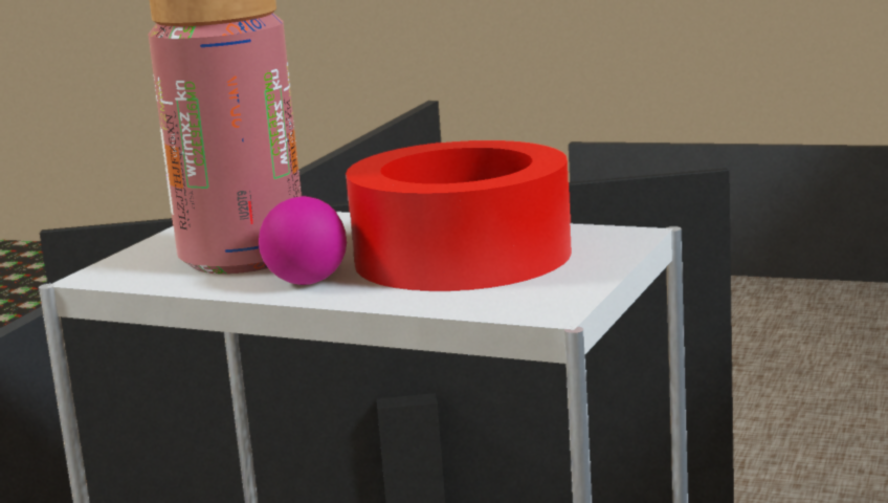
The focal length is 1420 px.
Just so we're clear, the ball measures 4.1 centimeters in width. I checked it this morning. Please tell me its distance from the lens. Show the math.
Physical size = 4.1 cm (your figure)
Edge pixels: (259, 241), (346, 241)
Size in pixels = 346 − 259 = 87 px
Depth = focal length × physical size / size in pixels = 1420 × 4.1 / 87 = 66.9 cm
